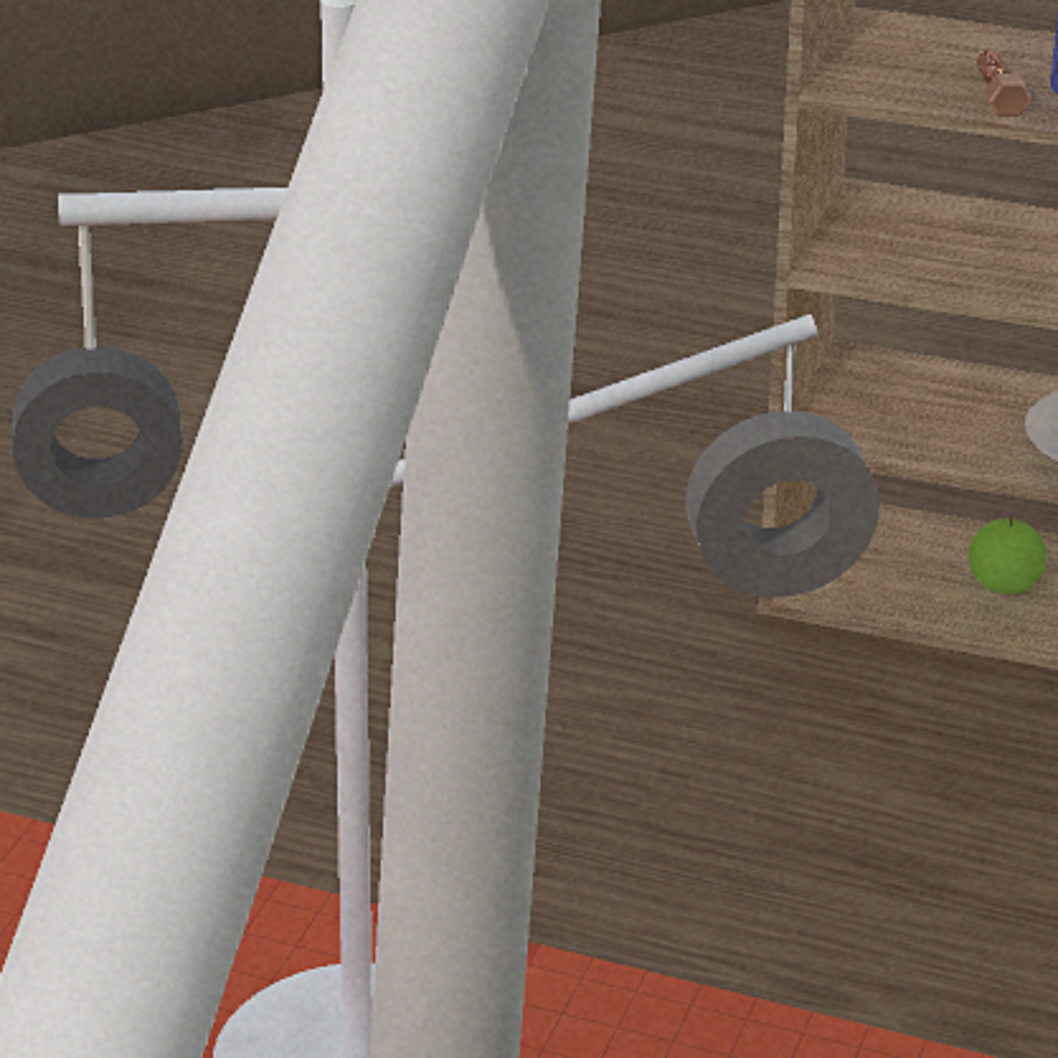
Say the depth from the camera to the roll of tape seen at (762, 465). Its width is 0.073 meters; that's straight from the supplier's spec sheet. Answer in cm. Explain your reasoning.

True size = 7.3 cm, as given
Edges: (695, 538), (867, 469)
Size in the image = √((867 - 695)² + (538 - 469)²) = 185 px
Focal length ≈ 3180 px
Depth = focal length × true size / size in the image = 3180 × 7.3 / 185 = 125.5 cm
